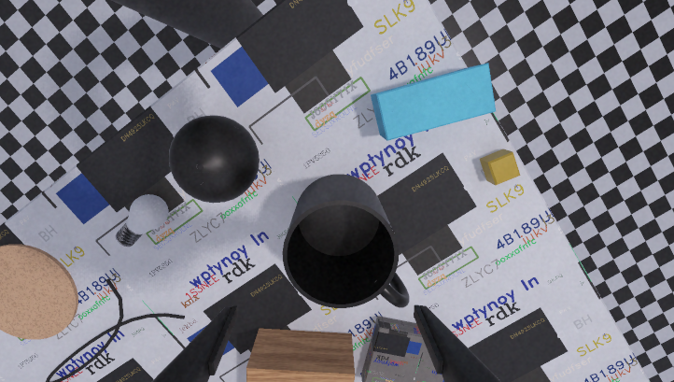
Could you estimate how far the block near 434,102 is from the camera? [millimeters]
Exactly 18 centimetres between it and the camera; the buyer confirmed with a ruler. 180
